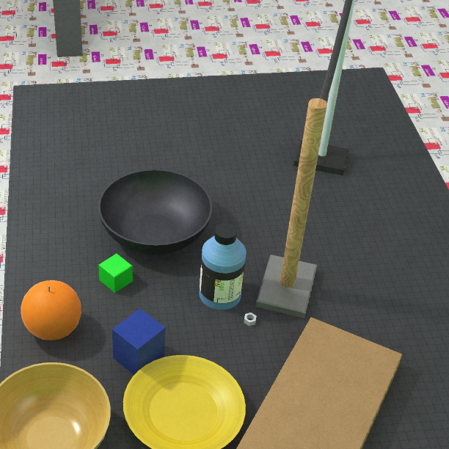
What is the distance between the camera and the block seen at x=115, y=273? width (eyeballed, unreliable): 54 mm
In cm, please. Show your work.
Real size ~ 4.9 cm
Edge pixels: (102, 281), (129, 263)
Size in the image = sqrt((129 - 102)**2 + (281 - 263)**2) = 32 px
Focal length ~ 850 px
Depth = focal length * real size / size in the image = 850 * 4.9 / 32 = 130.2 cm
